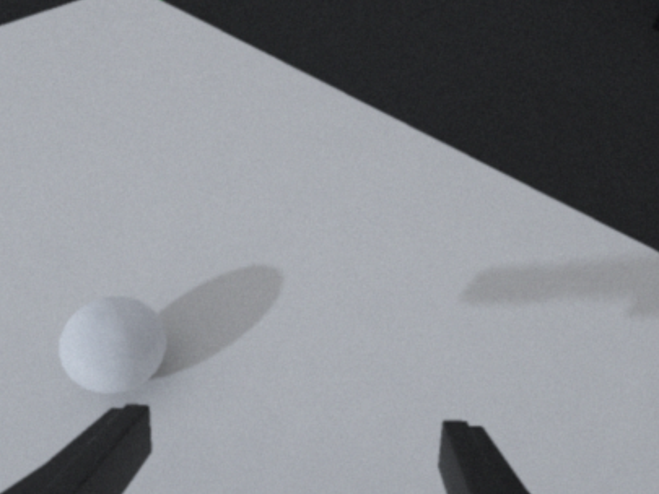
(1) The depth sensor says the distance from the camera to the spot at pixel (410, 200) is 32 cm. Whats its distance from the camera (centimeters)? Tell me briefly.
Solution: 32 centimetres from the camera.
